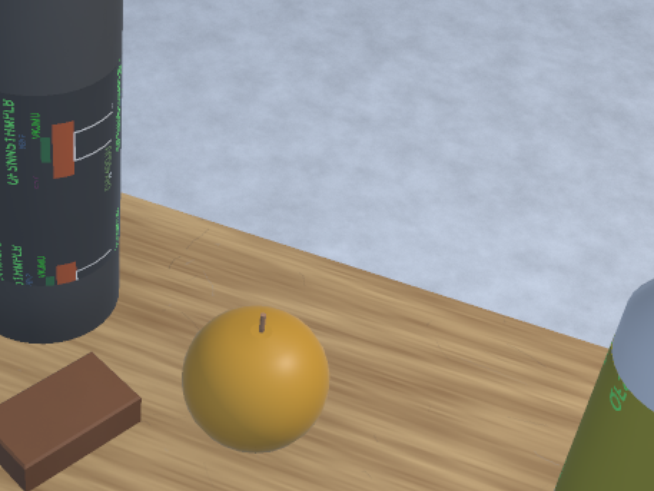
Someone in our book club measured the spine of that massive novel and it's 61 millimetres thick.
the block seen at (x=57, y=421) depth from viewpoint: 547 millimetres
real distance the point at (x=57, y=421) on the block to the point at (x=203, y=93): 1362 millimetres
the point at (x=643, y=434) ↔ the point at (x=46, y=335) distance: 289 millimetres
